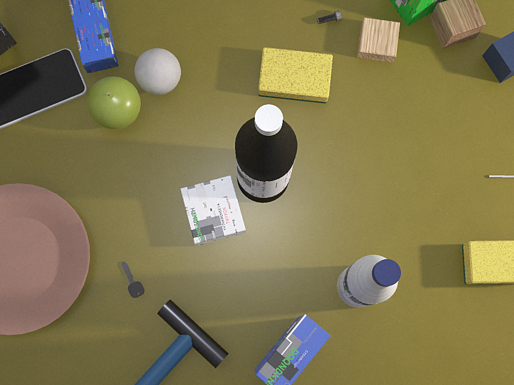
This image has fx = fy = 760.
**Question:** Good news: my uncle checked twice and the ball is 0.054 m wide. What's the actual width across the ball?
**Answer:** The answer is 0.054 m.

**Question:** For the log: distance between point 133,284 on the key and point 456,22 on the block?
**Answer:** Straight line: 0.496 m.

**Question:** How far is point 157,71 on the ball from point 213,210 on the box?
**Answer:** 0.175 m

